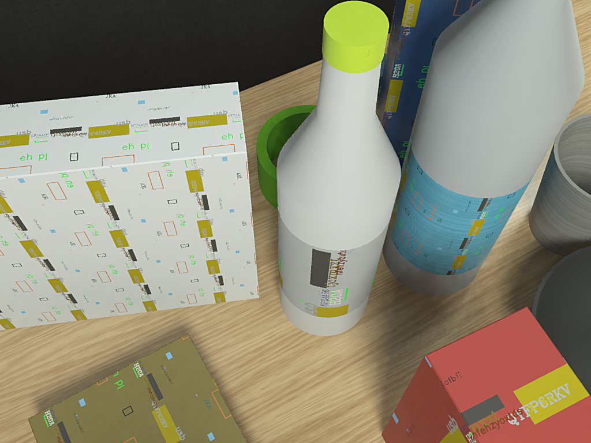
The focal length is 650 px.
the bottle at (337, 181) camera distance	36.2 cm
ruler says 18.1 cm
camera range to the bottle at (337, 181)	18.1 cm
